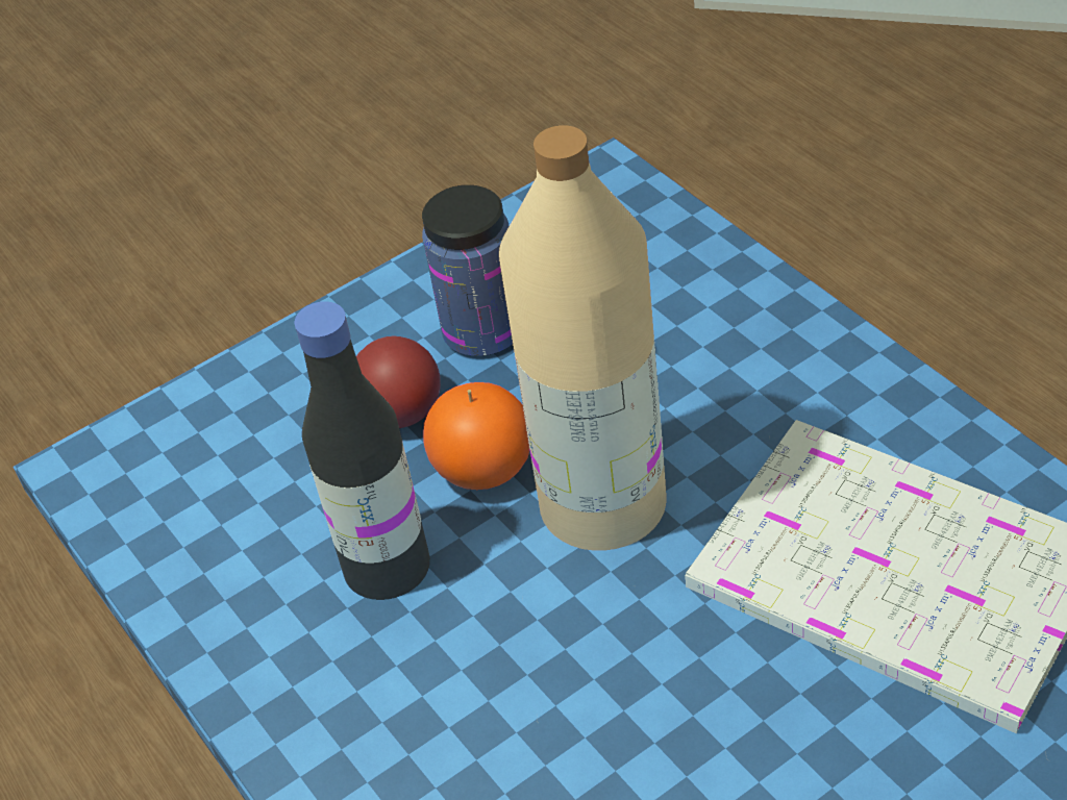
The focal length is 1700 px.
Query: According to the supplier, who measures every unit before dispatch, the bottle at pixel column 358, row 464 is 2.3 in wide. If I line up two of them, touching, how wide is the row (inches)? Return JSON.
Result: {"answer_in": 4.6}
